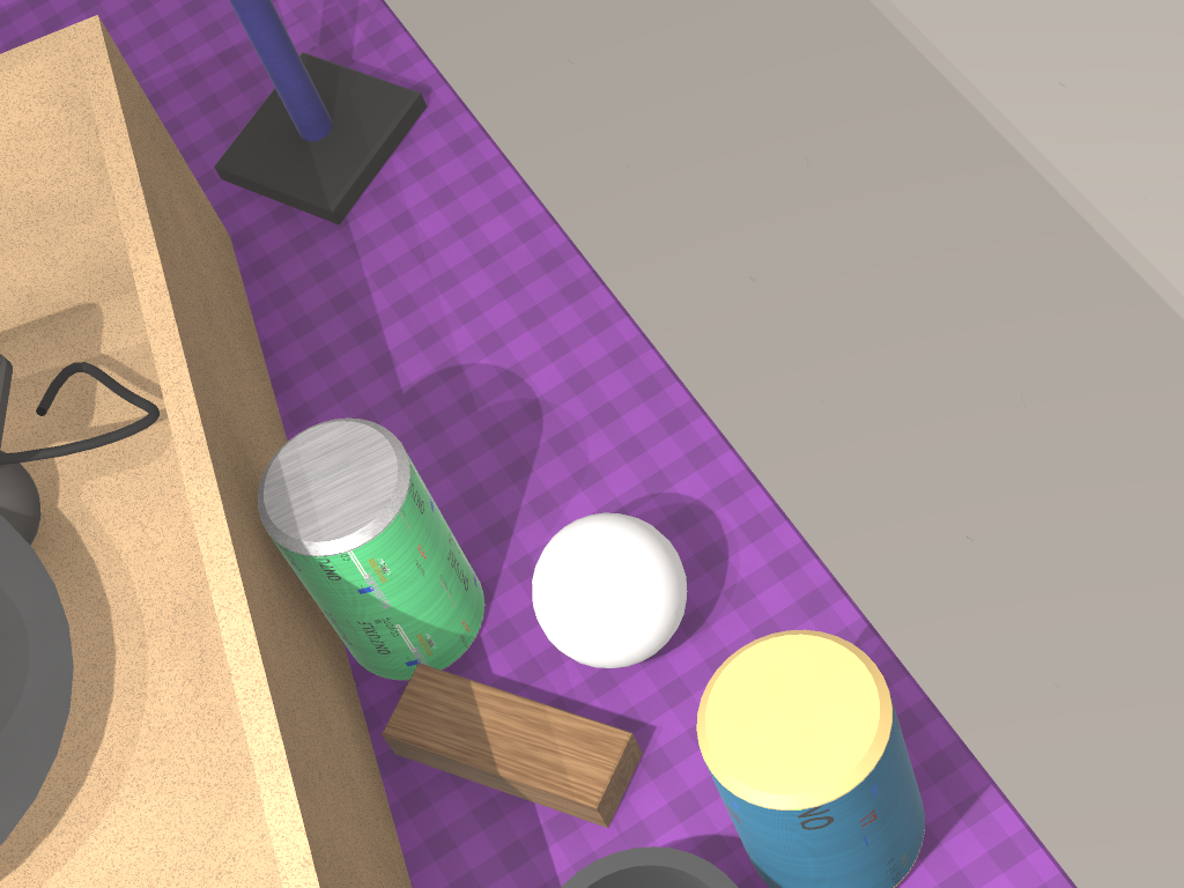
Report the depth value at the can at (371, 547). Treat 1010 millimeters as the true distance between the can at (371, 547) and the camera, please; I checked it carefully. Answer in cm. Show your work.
Depth = 101.0 cm (given)
Answer: 101.0 cm
